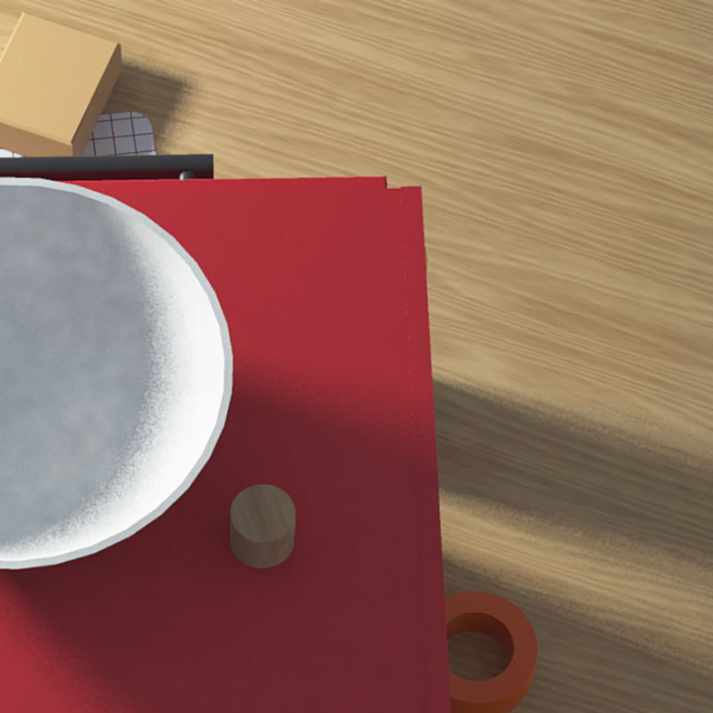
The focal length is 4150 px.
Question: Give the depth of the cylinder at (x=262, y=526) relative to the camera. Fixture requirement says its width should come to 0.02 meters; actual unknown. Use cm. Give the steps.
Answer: True span ≈ 2.2 cm
Edge pixels: (230, 526), (294, 526)
Apparent span = 294 - 230 = 64 px
Distance = focal length · true span / apparent span = 4150 · 2.2 / 64 = 142.7 cm
